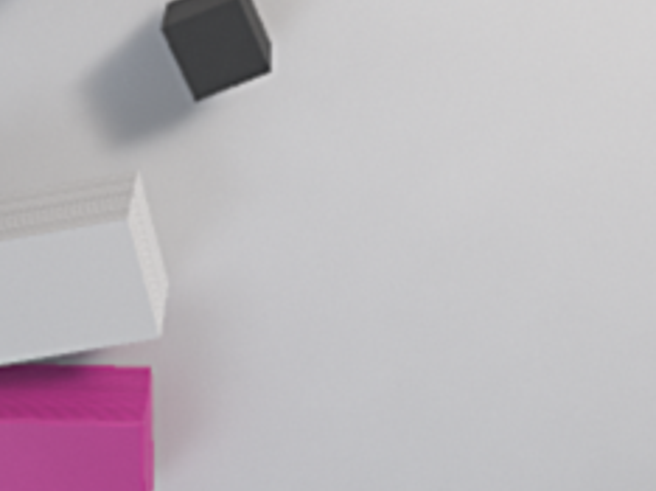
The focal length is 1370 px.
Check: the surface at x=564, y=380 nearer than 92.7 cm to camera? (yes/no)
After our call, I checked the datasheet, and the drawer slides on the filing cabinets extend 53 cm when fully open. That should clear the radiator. yes
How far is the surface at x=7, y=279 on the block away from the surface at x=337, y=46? 14 cm
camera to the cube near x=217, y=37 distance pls 44.6 cm
